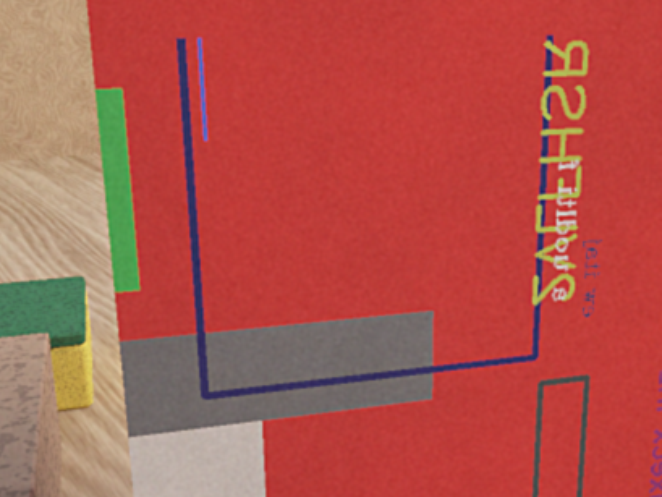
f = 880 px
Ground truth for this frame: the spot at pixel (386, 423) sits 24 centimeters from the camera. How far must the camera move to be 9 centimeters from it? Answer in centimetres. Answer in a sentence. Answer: It works out to 15 centimeters.
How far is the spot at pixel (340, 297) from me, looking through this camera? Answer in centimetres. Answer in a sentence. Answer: That's 22.8 centimeters.
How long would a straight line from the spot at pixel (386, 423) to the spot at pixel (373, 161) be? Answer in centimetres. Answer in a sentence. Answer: I get 7.2 centimeters.
